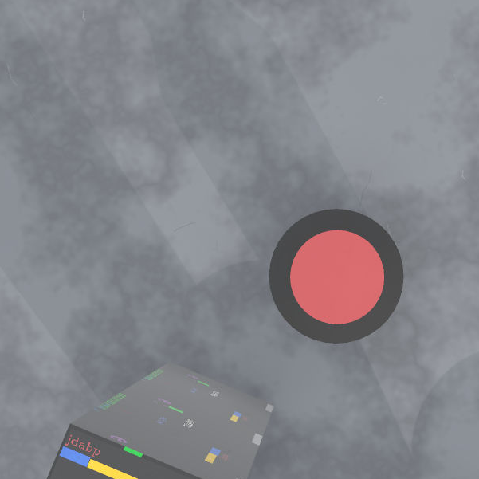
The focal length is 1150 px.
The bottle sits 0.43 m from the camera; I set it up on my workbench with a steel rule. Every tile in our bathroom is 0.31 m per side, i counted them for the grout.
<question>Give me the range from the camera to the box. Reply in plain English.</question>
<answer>The camera is 0.336 m from the box.</answer>
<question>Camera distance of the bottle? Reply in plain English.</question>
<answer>0.43 m from the camera.</answer>
